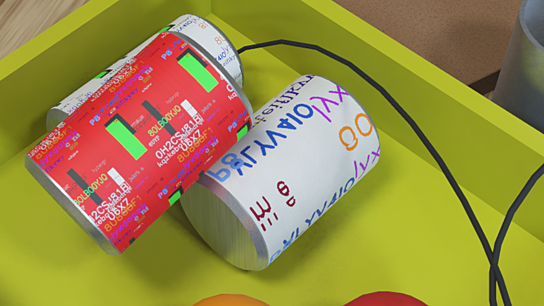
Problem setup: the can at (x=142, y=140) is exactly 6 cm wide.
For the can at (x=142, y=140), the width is 6 cm.
